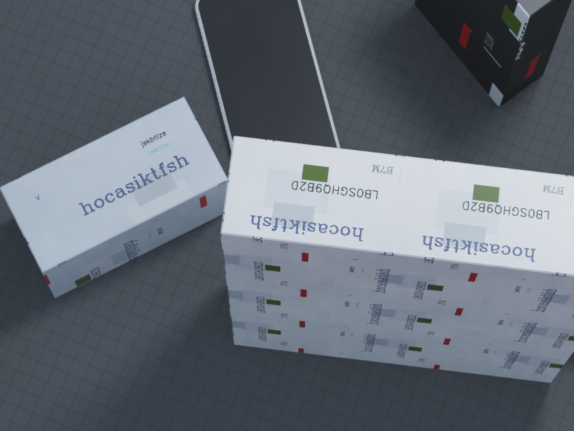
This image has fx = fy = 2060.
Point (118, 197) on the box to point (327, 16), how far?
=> About 0.7 feet.
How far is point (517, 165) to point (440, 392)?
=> 0.5 feet or so.
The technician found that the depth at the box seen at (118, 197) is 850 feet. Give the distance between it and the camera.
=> That 850 feet doesn't fit this picture. I'd estimate 4.2 feet.
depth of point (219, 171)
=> About 4.2 feet.
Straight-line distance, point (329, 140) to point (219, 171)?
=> About 0.3 feet apart.
